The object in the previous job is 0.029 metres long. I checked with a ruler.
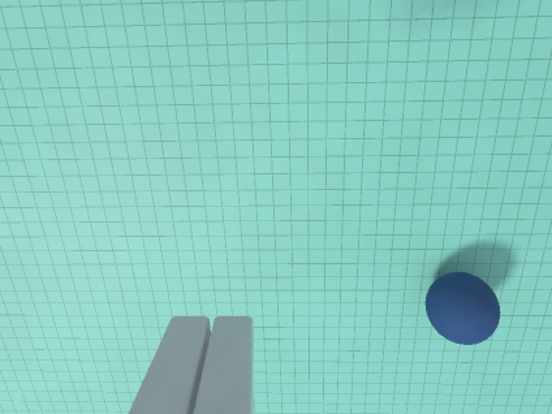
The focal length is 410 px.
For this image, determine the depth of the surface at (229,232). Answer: I'd estimate 0.25 metres.
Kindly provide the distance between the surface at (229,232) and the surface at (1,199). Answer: Somewhere around 0.135 metres.
